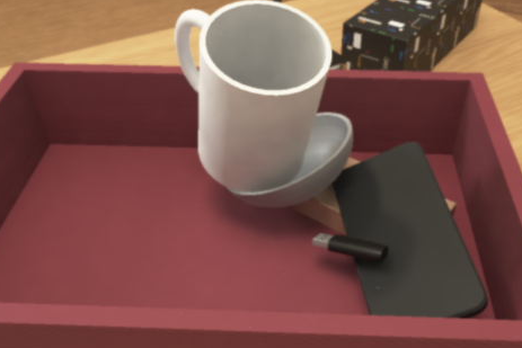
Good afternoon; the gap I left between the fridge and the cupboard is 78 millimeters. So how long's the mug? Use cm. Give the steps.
Depth ~ 37.0 cm
Opposite edges: (245, 2), (277, 186)
Size in the image = sqrt((277 - 245)**2 + (186 - 2)**2) = 187 px
Focal length ~ 570 px
True size = depth * size in the image / focal length = 37.0 * 187 / 570 = 12.1 cm
